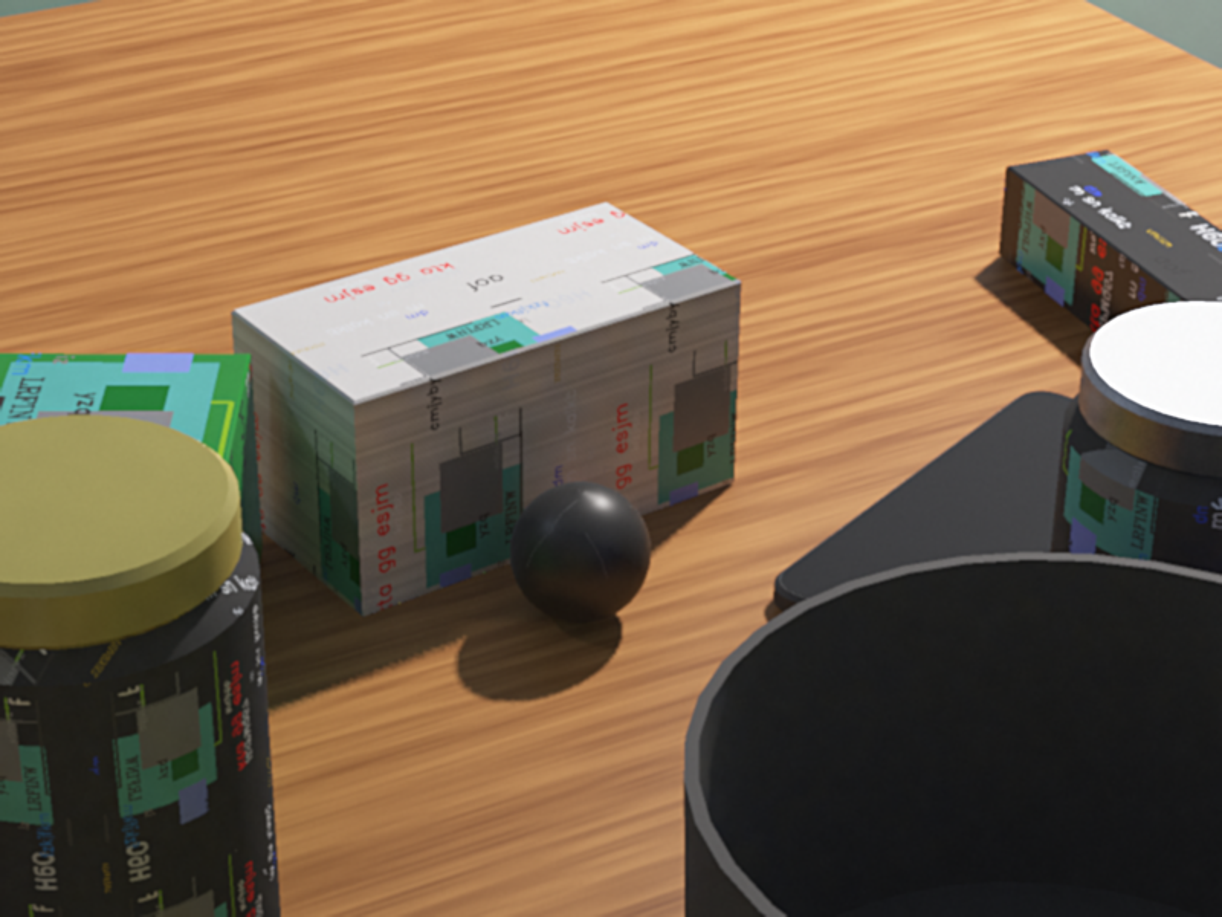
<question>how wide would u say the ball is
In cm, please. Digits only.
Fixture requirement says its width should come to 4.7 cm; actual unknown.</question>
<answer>3.9</answer>
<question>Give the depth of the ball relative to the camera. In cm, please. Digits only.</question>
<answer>76.1</answer>
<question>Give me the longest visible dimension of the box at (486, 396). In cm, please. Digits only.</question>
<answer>14.8</answer>
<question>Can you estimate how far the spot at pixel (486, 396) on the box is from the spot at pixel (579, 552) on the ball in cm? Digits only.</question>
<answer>5.4</answer>
